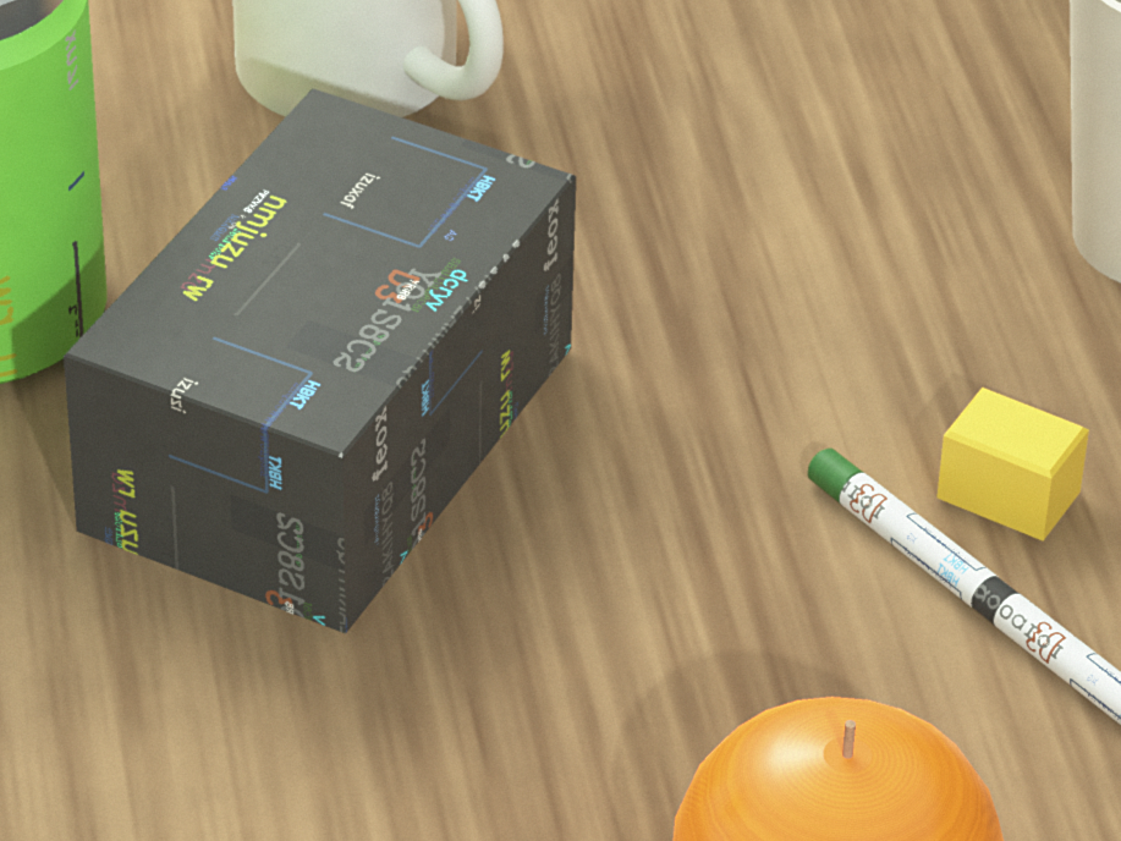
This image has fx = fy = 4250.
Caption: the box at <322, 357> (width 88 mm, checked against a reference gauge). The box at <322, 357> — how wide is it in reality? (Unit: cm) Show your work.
Physical size ≈ 8.8 cm (your figure)
No estimate is needed, so the answer is 8.8 cm.
